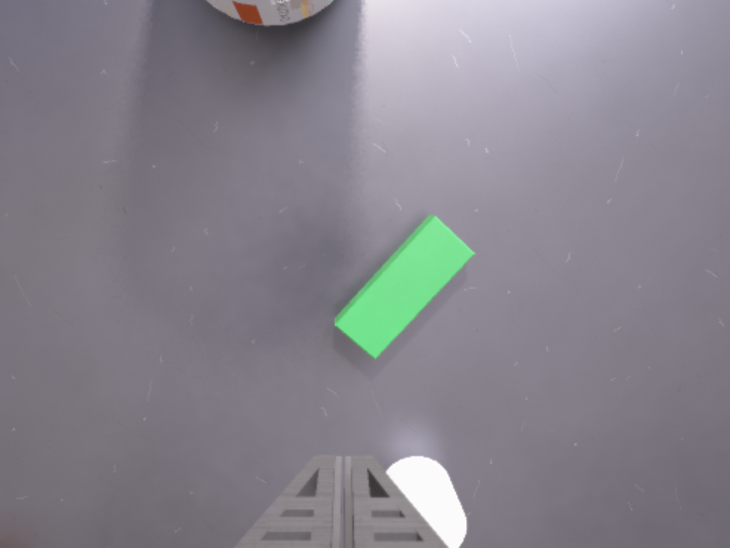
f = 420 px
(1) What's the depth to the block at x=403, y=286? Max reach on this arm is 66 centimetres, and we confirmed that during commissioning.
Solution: 17.2 centimetres.
